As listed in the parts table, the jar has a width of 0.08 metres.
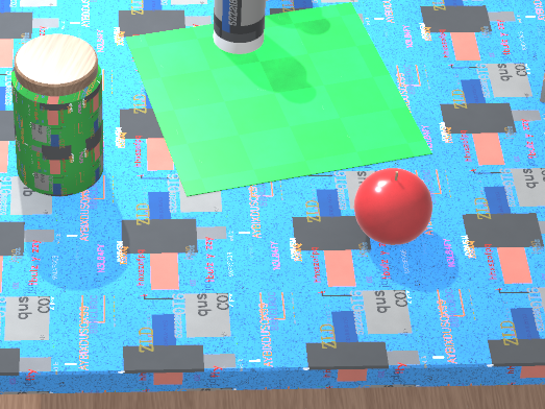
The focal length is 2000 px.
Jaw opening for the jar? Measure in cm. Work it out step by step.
Real size = 8.0 cm (your figure)
So the width is 8.0 cm.
